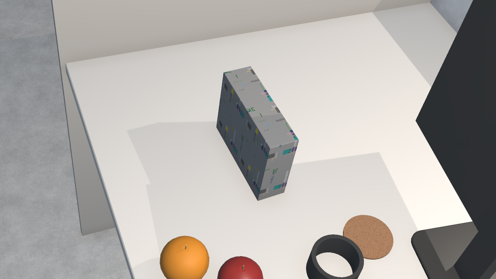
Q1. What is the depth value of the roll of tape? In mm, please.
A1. 1138mm

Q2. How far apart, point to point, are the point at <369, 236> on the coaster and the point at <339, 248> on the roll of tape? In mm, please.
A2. 78mm

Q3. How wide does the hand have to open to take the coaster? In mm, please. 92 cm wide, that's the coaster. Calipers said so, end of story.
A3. 92 cm can't be right. It looks like about 92mm.

